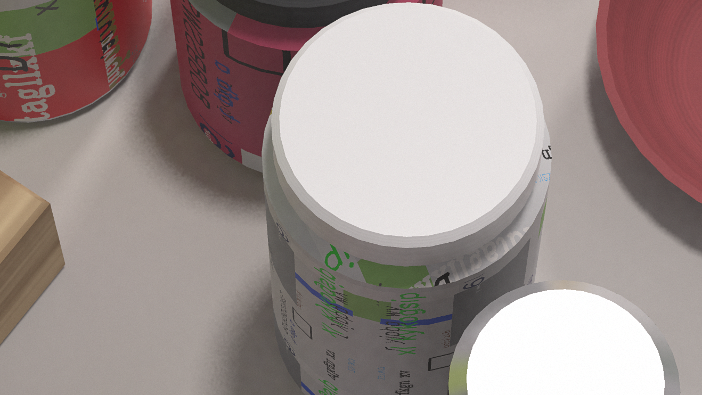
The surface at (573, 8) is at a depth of 81.1 centimetres.
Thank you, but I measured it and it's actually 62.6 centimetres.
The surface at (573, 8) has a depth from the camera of 62.6 centimetres.
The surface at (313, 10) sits 53.7 centimetres from the camera.
